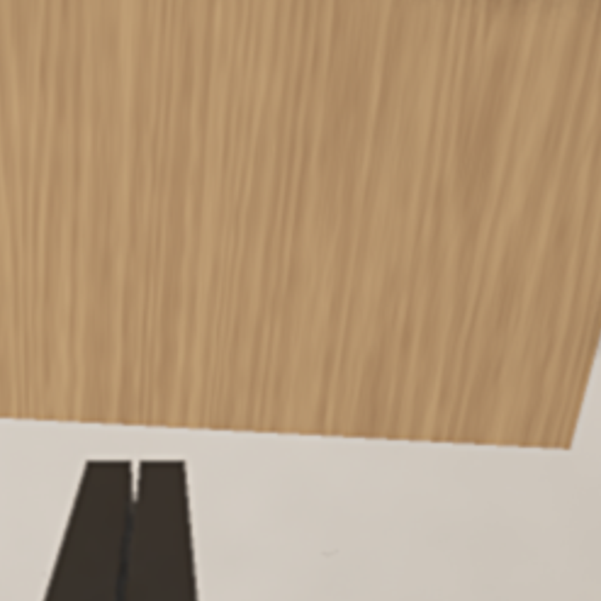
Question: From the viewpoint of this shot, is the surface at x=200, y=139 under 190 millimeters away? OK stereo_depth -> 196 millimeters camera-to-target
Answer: No

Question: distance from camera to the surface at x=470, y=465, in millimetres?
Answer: 252 millimeters

